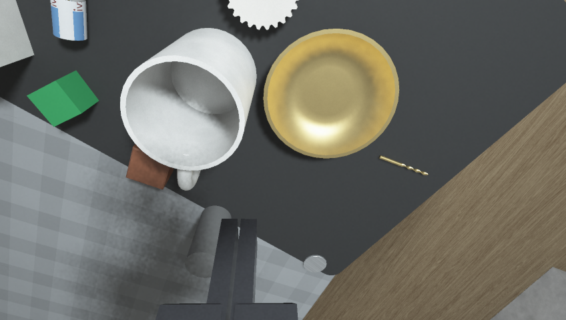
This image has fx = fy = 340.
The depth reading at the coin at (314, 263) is 14.5 inches.
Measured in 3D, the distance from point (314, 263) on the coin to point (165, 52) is 10.7 inches.
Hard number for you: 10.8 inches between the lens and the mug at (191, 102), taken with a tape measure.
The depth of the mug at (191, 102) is 10.8 inches.
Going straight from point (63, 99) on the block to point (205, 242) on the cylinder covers 6.1 inches.
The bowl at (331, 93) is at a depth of 10.6 inches.
